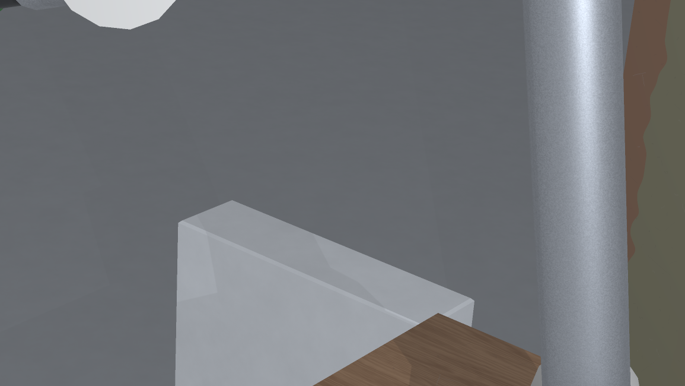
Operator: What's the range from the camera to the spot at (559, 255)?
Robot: 83.4 cm
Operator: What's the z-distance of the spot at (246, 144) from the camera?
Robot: 358.5 cm
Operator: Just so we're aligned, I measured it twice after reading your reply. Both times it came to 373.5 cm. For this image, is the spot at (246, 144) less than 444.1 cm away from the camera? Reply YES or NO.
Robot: YES
